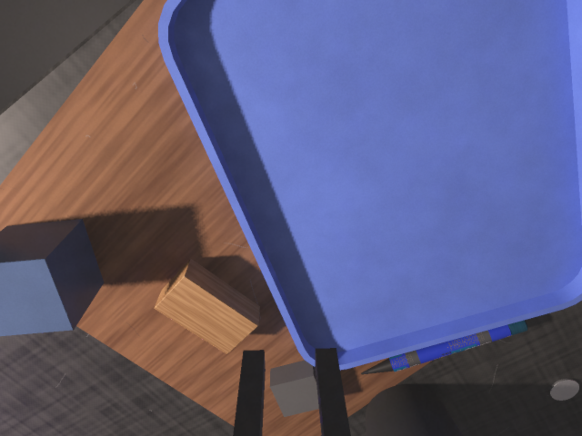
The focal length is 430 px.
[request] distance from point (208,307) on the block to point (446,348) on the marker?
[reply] about 7 in
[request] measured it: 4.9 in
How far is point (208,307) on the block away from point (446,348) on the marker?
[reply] 4.9 in
